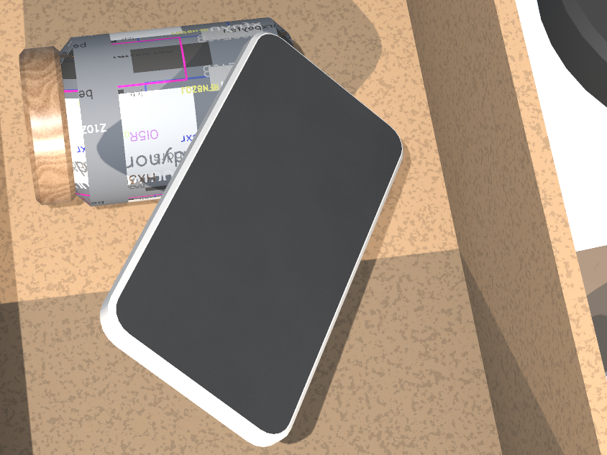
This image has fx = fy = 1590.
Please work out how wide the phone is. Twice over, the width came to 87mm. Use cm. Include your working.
Physical size = 8.7 cm, as given
No estimate is needed, so the answer is 8.7 cm.
